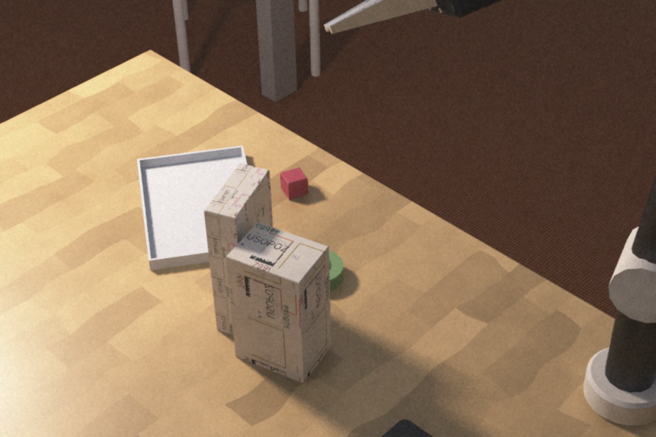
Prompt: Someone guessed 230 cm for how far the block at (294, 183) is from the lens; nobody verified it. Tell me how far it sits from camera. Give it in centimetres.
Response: 152.7 cm.

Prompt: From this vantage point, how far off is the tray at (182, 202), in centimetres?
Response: 153.7 cm.

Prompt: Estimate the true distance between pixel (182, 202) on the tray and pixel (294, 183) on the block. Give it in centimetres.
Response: 15.1 cm.

